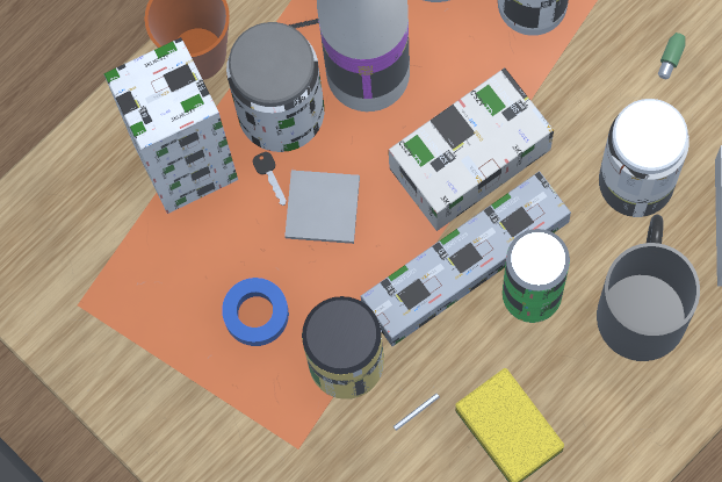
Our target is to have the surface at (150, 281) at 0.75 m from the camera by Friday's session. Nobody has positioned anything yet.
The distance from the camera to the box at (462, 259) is 2.12 m.
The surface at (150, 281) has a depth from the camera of 2.17 m.
